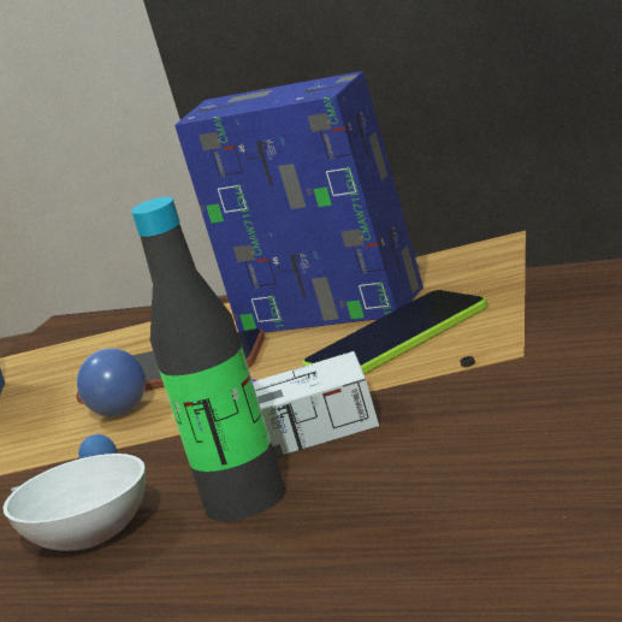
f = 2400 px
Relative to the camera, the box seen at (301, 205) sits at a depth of 6.5 feet.
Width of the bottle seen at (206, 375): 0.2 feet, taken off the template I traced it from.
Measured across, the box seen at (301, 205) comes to 0.5 feet.
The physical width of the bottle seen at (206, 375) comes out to 0.2 feet.
